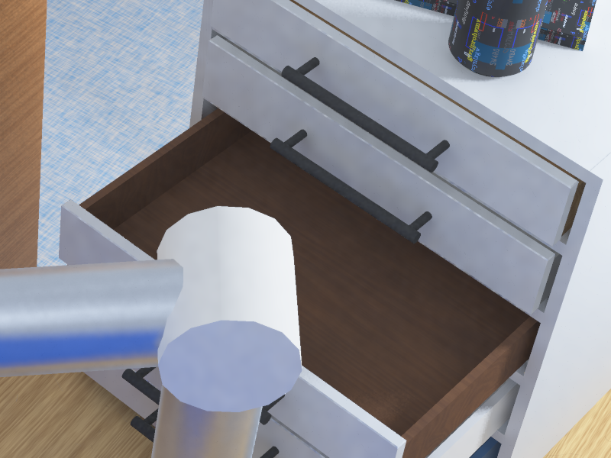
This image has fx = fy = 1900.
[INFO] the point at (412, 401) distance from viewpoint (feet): 5.5
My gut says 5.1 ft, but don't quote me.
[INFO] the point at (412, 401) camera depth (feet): 5.5
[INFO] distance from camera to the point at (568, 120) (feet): 5.1
